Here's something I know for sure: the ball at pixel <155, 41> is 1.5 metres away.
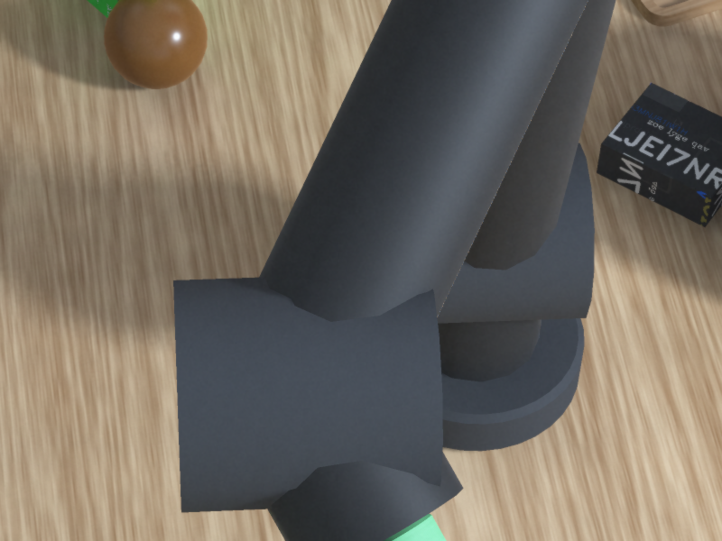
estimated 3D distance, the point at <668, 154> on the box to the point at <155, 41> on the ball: 0.306 metres
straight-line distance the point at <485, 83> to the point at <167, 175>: 0.542 metres
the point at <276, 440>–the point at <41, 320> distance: 0.483 metres
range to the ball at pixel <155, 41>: 1.5 metres
